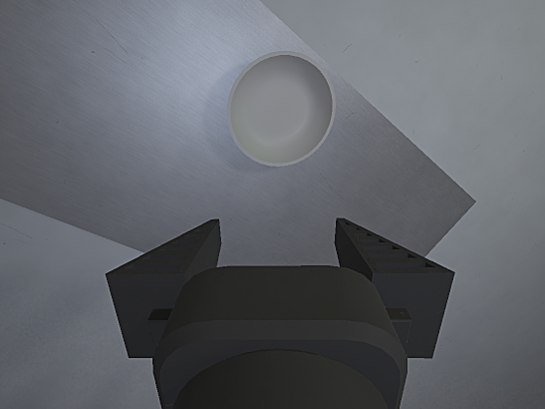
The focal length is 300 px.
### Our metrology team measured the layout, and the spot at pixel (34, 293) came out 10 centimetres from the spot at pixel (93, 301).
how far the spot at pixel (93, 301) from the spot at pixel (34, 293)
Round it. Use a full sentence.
The segment joining the spot at pixel (93, 301) and the spot at pixel (34, 293) has a length of 10 centimetres.

